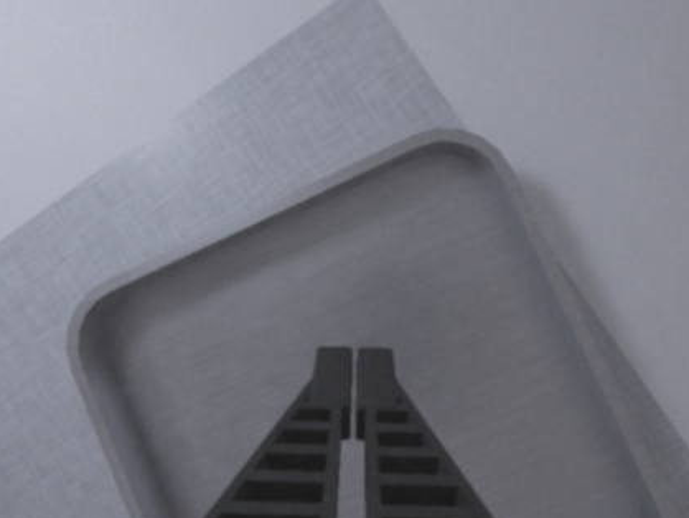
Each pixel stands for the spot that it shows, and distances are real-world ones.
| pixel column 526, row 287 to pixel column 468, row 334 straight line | 4 cm |
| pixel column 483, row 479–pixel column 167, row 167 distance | 25.7 cm |
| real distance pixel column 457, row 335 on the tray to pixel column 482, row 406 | 4.1 cm |
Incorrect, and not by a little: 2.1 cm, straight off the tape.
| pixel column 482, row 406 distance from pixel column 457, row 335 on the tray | 2.1 cm |
